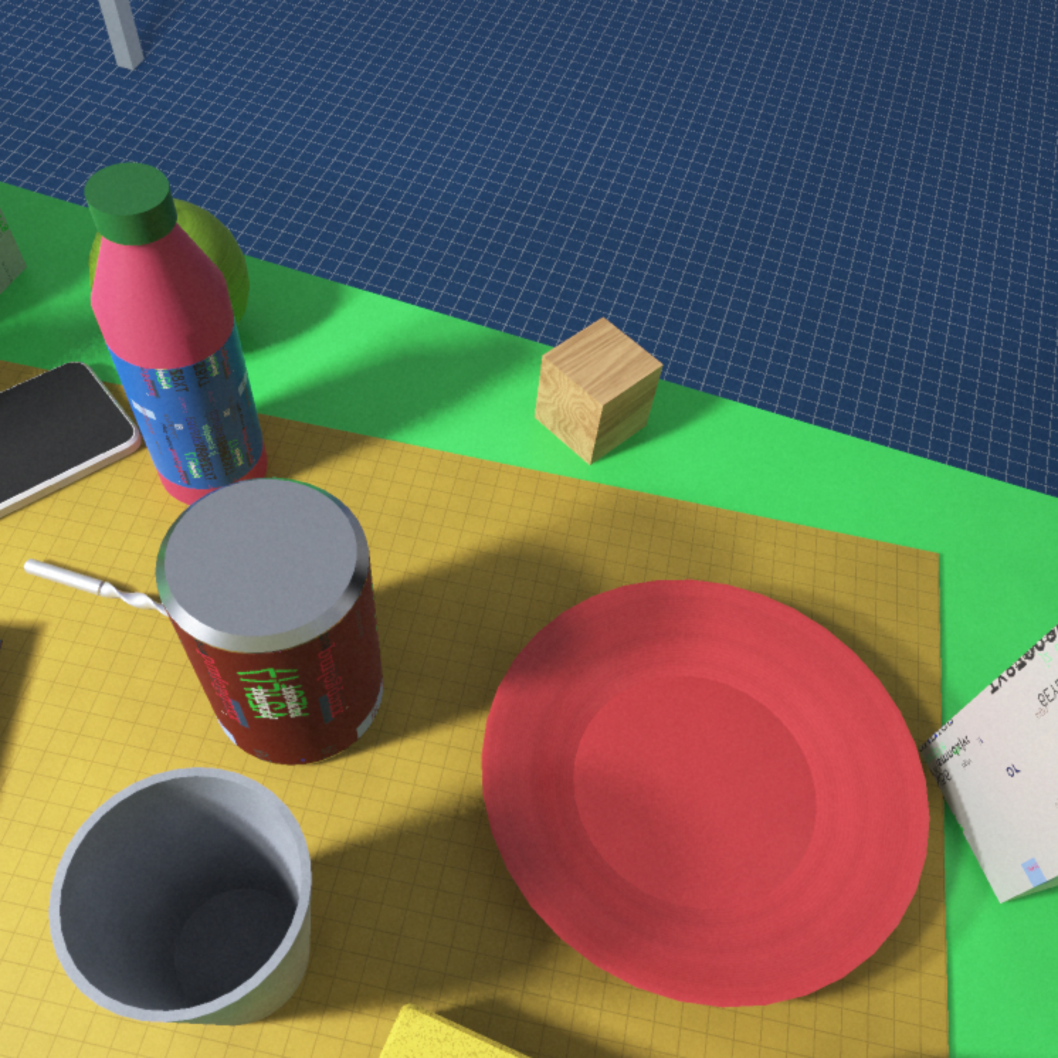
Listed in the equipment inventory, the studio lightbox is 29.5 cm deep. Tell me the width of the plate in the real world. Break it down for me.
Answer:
Depth ≈ 39.8 cm
Endpoints: (502, 682), (908, 903)
Span in the image = √((908 - 502)² + (903 - 682)²) = 462 px
Focal length ≈ 960 px
True span = depth × span in the image / focal length = 39.8 × 462 / 960 = 19.2 cm
